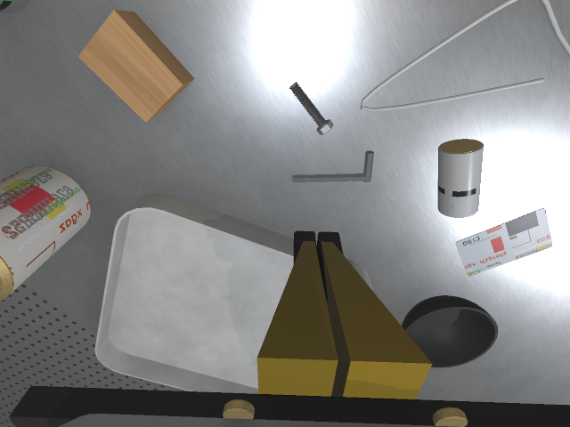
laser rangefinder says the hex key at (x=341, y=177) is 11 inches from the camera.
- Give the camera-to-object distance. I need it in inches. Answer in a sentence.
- The depth is 11 inches.
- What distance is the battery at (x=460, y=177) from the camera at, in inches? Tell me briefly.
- Depth: 9.8 inches.
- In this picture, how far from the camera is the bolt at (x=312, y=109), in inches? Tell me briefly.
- 9.7 inches.
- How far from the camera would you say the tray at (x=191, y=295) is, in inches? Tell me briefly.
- 14.3 inches.
